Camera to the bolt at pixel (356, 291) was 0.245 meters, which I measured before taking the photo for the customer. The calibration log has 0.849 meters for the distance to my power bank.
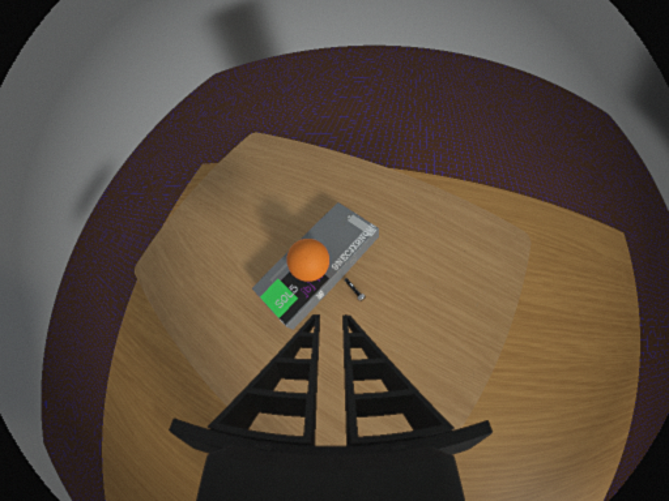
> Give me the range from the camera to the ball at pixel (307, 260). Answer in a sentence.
The camera sees the ball at pixel (307, 260) at a depth of 0.208 meters.
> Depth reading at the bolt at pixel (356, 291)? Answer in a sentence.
The bolt at pixel (356, 291) sits 0.245 meters from the camera.
